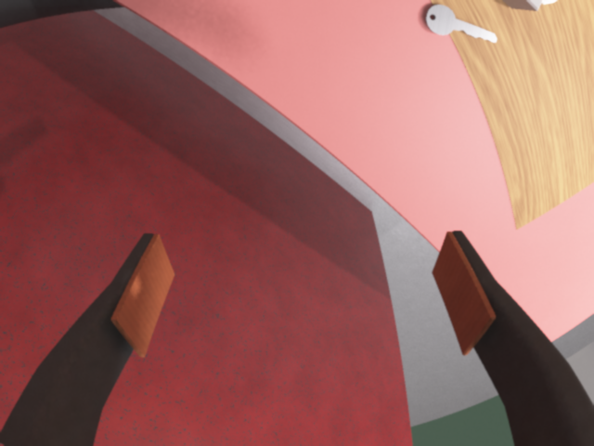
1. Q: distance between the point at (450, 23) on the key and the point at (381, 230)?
119.3cm
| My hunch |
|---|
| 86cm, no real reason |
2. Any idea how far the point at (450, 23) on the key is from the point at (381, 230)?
119.3cm
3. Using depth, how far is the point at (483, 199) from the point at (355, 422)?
47.7cm
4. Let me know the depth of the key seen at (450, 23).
13.9cm
